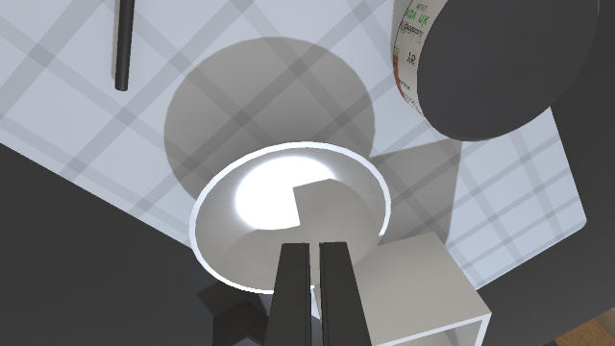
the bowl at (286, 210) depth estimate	213 mm
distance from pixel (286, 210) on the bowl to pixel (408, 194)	85 mm
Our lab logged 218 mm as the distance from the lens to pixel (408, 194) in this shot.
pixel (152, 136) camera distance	162 mm
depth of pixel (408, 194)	218 mm
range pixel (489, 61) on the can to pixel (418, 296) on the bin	139 mm
